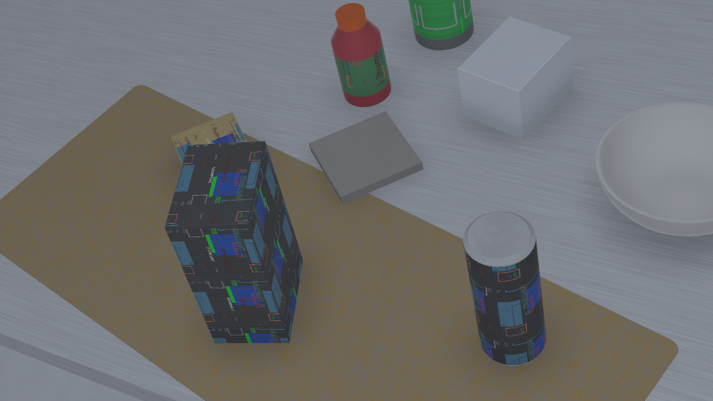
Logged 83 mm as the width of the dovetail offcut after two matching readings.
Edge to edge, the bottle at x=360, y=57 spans 49 mm.
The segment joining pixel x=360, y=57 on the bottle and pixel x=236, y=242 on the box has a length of 310 mm.
